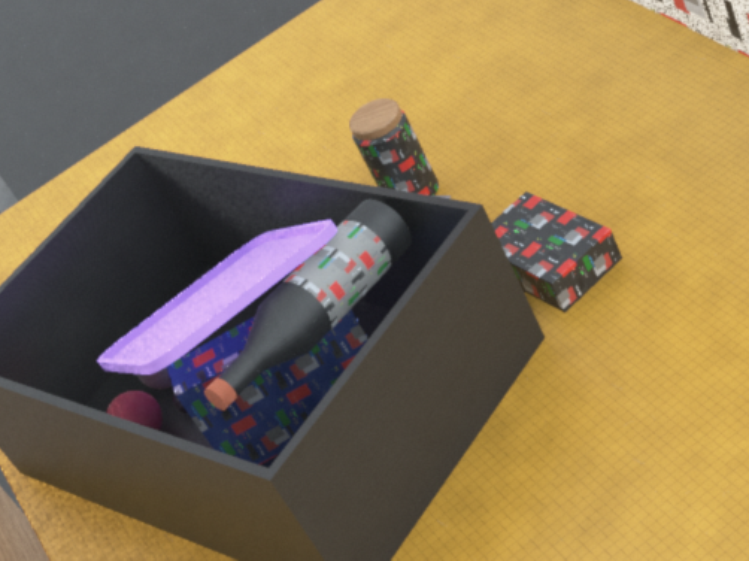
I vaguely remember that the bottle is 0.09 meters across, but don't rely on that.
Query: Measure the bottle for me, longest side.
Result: roughly 0.31 meters
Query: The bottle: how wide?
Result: roughly 0.07 meters
